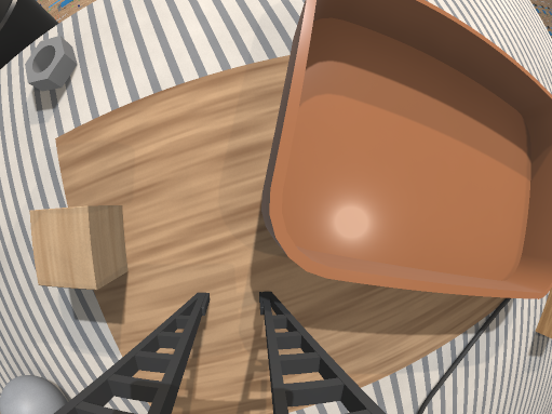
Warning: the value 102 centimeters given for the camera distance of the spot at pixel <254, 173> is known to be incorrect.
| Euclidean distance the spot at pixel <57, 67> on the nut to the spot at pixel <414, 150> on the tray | 22.4 centimeters. |
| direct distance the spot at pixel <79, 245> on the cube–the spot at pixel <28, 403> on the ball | 12.7 centimeters. |
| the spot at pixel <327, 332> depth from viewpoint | 14.8 centimeters. |
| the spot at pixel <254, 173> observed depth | 14.2 centimeters. |
